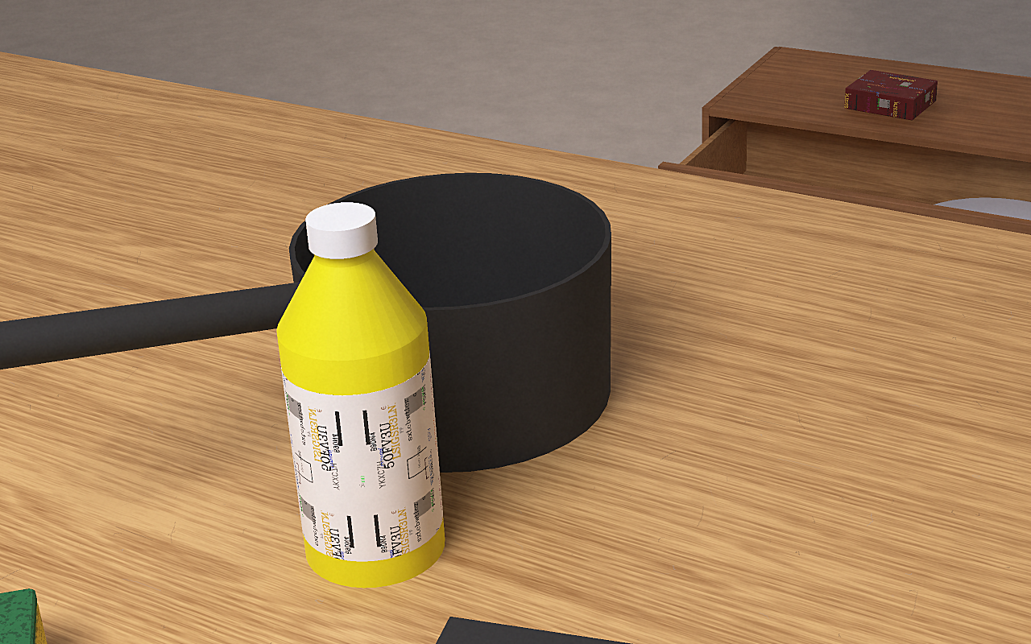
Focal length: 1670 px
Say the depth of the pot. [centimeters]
about 97.5 cm
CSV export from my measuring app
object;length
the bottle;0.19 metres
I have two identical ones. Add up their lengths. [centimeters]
38 cm
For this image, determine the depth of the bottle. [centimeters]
about 76.8 cm
